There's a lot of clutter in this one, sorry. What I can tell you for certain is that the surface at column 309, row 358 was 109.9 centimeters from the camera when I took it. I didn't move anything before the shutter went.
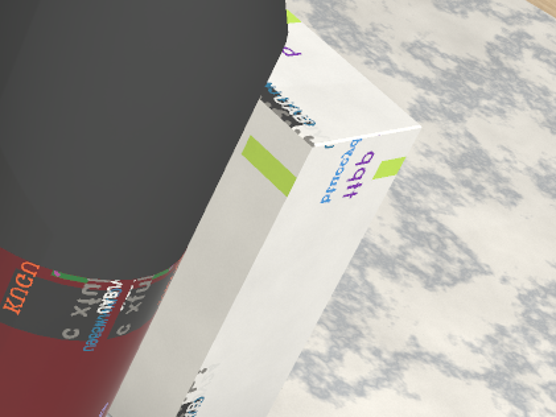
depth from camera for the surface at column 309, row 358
Based on your figure, 109.9 centimeters.
